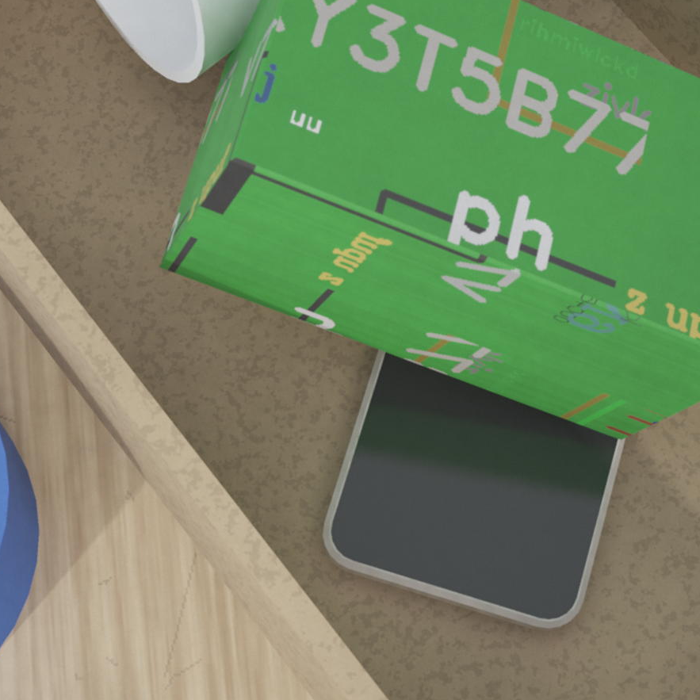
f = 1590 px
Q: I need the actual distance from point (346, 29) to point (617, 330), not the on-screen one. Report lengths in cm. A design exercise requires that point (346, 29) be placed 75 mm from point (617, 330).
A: Around 8.9 centimeters.
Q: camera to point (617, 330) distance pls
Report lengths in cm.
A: 35.4 centimeters from the camera.
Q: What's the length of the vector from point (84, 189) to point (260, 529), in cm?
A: Straight line: 10.9 centimeters.
